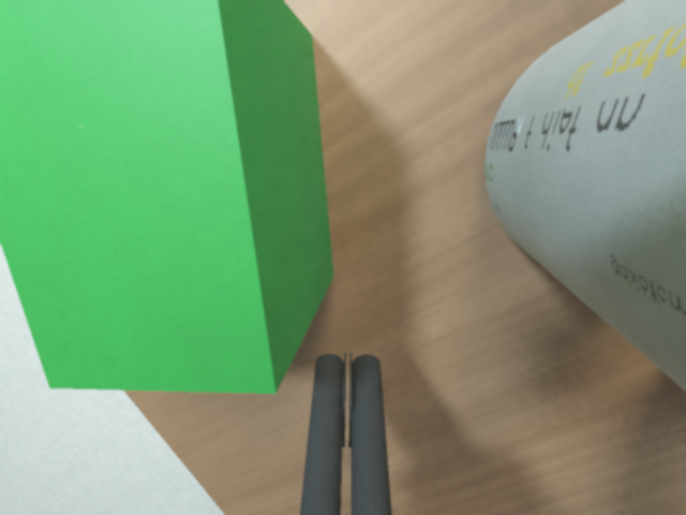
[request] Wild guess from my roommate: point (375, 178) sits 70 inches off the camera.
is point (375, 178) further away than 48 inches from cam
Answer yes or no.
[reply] No
